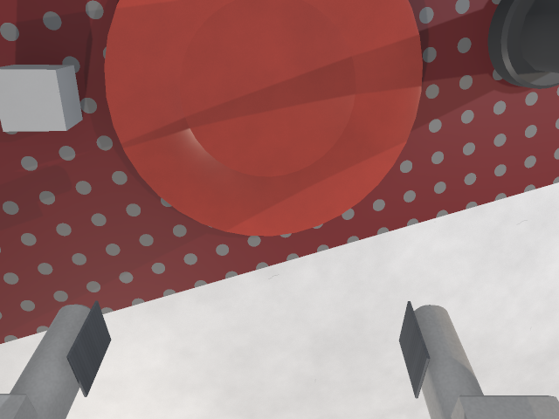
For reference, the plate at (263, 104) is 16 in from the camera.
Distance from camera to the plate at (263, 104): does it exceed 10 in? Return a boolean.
true
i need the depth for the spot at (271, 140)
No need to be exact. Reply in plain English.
The camera is 17 in from the spot at (271, 140).
